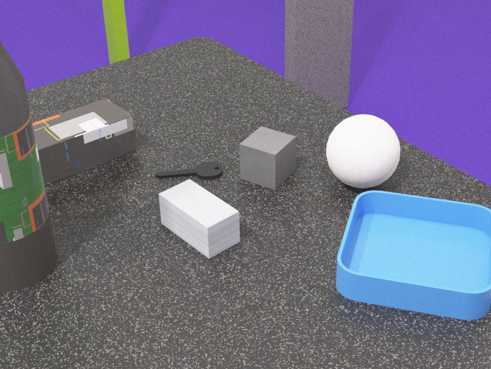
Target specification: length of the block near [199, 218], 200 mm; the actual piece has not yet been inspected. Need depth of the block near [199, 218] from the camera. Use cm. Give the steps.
True size ~ 6.5 cm
Endpoints: (164, 191), (235, 243)
Apparent size = sqrt((235 - 164)**2 + (243 - 191)**2) = 88 px
Focal length ~ 810 px
Distance from the camera = focal length * true size / apparent size = 810 * 6.5 / 88 = 59.8 cm
